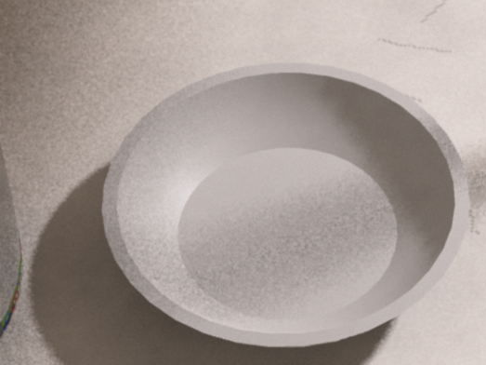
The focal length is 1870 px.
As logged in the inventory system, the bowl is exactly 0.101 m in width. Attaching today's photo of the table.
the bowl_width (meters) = 0.101
